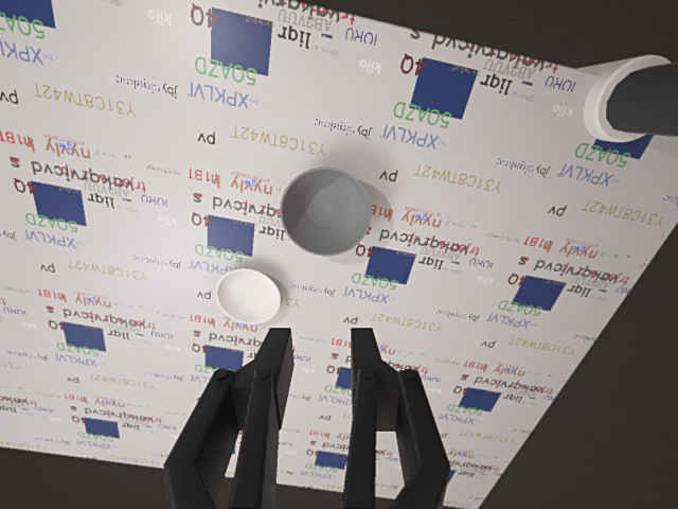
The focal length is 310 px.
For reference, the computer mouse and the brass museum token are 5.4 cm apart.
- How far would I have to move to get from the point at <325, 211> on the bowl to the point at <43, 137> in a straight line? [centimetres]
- 37.7 centimetres.
